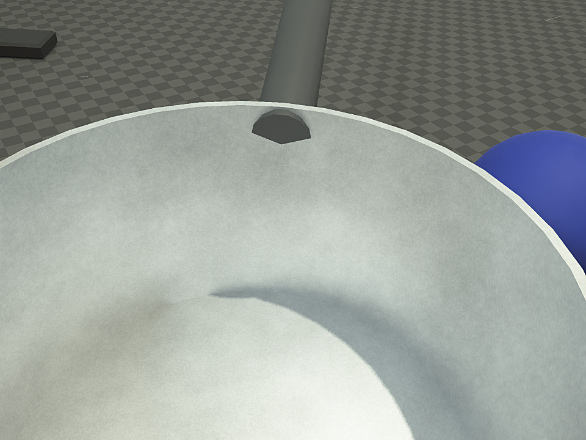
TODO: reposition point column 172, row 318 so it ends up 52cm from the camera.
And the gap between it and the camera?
24.1cm
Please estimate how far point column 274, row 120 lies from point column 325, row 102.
20.6cm
